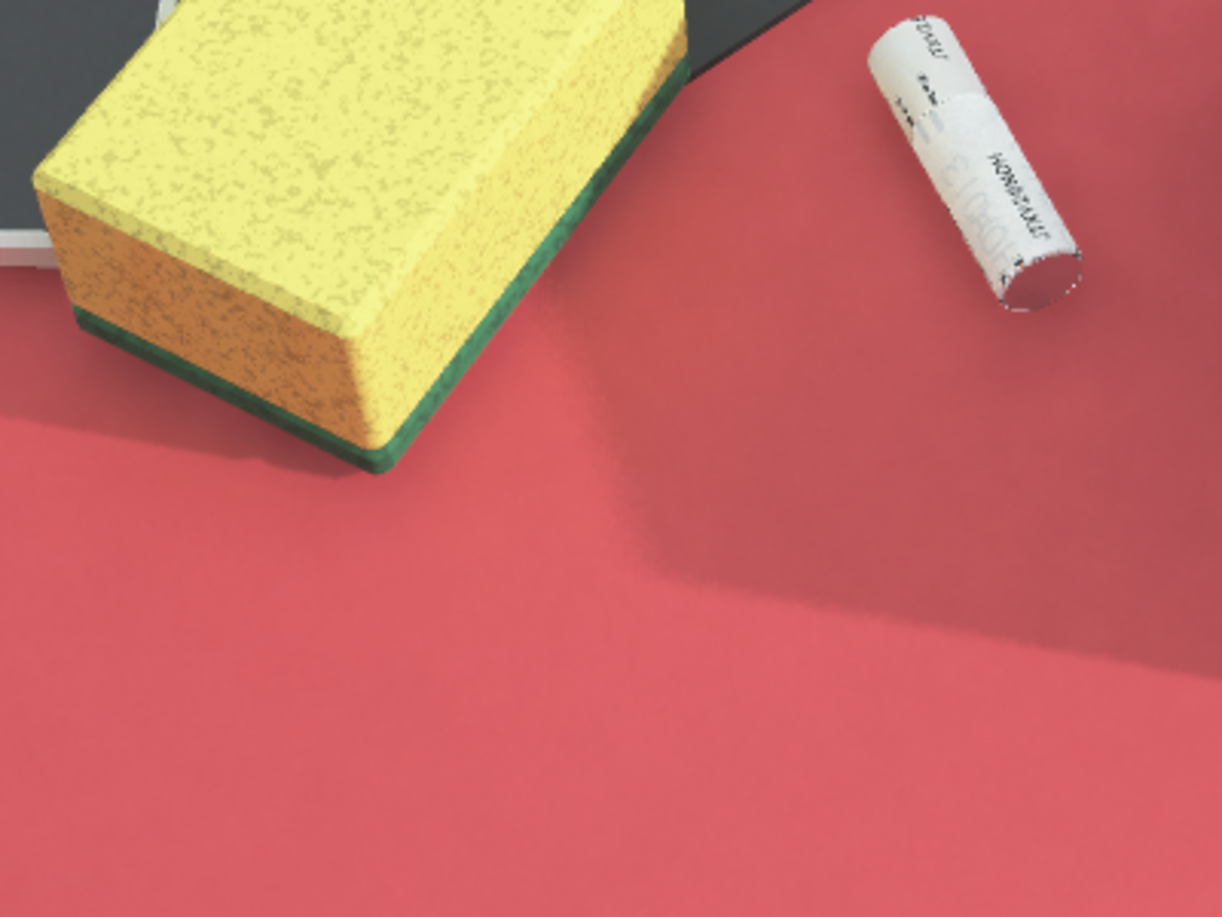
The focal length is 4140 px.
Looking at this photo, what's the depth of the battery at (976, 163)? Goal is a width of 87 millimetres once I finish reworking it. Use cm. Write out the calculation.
Physical size ≈ 1.4 cm
Edge pixels: (936, 186), (1013, 141)
Size in the image = √((1013 - 936)² + (186 - 141)²) = 89 px
Distance = focal length × physical size / size in the image = 4140 × 1.4 / 89 = 65.1 cm
